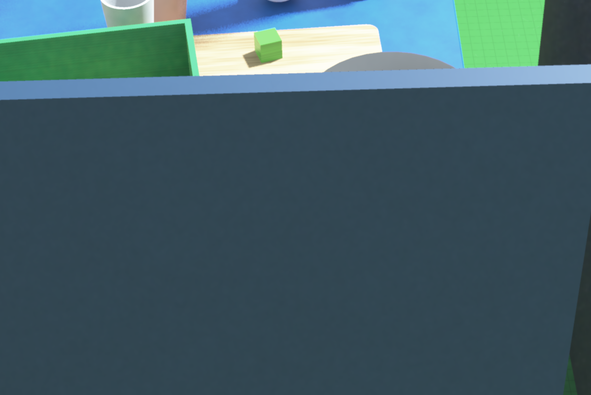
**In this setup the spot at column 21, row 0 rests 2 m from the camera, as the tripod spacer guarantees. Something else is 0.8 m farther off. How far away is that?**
2.8 m

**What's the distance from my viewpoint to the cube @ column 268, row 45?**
approximately 1.868 m

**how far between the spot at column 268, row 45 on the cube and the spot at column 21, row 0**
approximately 0.372 m

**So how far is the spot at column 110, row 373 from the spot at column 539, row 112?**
approximately 0.432 m

